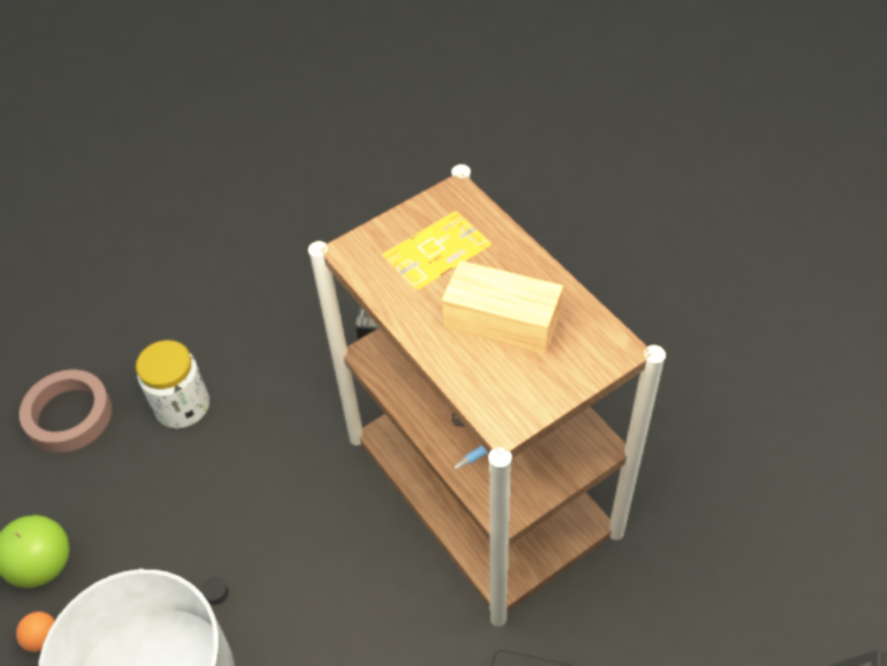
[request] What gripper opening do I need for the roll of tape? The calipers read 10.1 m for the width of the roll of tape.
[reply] 10.1 m can't be right. It looks like about 10.1 cm.
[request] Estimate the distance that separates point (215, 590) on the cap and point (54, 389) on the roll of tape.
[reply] Somewhere around 35.5 cm.
